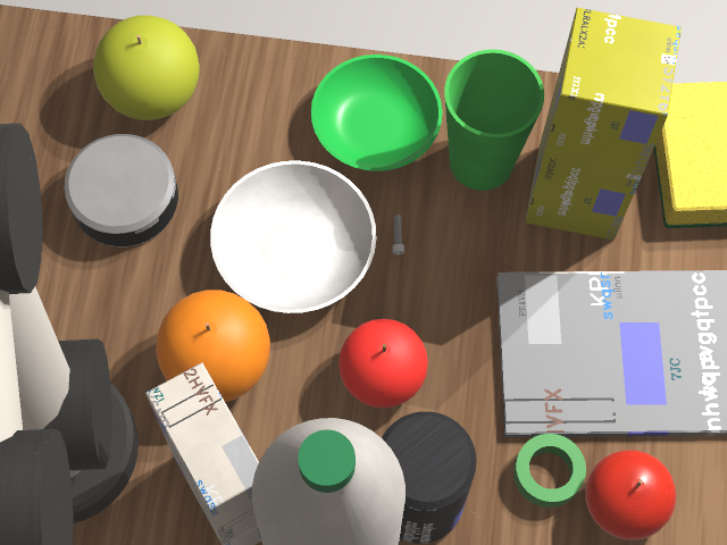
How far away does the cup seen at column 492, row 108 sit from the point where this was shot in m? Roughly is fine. approximately 1.14 m
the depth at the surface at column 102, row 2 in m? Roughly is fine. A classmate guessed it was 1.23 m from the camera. approximately 2.11 m
